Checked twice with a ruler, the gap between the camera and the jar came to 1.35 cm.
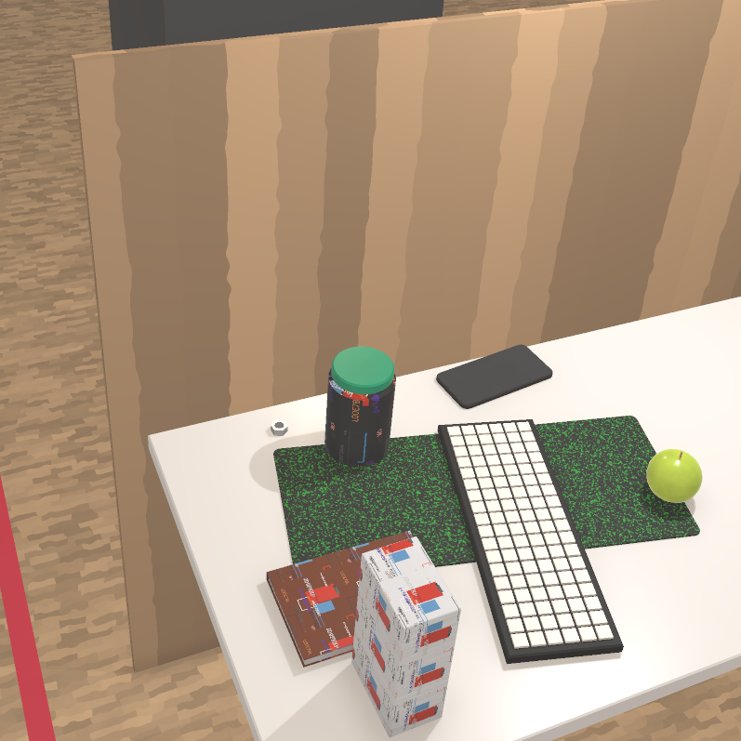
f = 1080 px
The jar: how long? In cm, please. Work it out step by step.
1.35 cm can't be right, so I'll go by the picture.
Distance ≈ 135.1 cm
Endpoints: (355, 466), (364, 347)
Span in the image = √((364 − 355)² + (466 − 347)²) = 119 px
Physical span = distance × span in the image / focal length = 135.1 × 119 / 1080 = 14.9 cm
